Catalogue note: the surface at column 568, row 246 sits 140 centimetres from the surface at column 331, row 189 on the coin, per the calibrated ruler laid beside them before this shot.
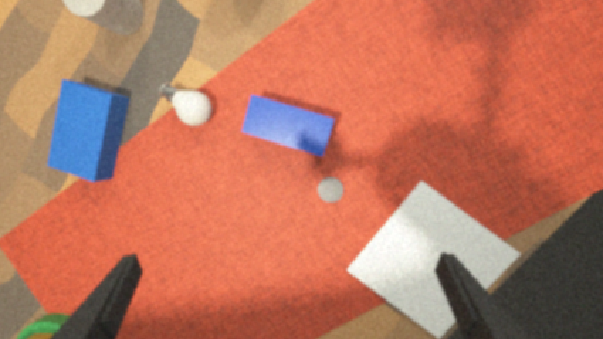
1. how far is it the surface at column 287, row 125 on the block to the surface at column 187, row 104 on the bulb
It comes to 10.8 centimetres.
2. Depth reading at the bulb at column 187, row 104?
35.4 centimetres.
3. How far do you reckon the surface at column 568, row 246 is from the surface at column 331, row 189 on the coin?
140 centimetres
